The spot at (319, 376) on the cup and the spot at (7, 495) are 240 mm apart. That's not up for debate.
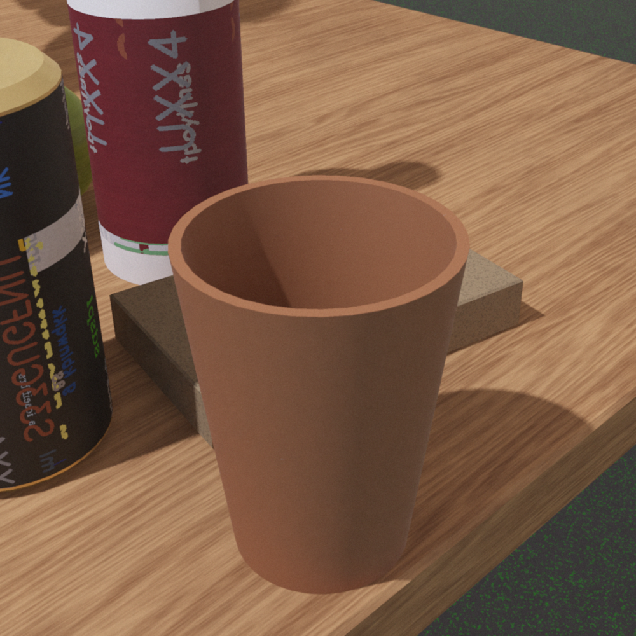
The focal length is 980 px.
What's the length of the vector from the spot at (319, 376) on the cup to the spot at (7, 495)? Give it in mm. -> 240 mm
